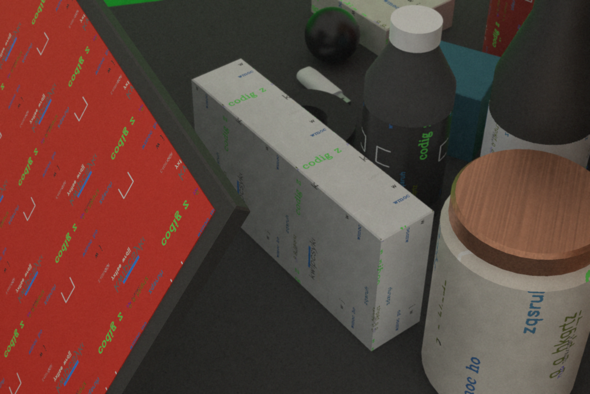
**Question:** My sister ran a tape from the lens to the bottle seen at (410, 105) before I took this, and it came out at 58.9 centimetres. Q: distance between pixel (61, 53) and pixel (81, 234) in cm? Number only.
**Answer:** 9.6

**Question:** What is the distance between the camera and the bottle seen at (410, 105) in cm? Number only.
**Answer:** 58.9

